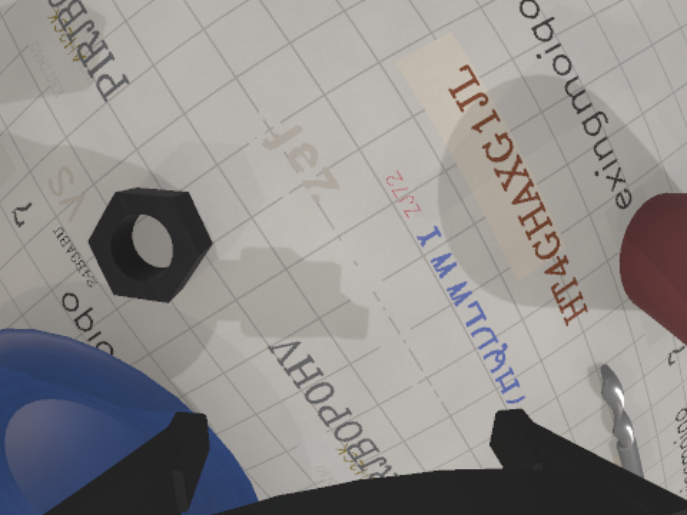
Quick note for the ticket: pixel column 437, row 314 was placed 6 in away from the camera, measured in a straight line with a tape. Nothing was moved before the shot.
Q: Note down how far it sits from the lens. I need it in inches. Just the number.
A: 6
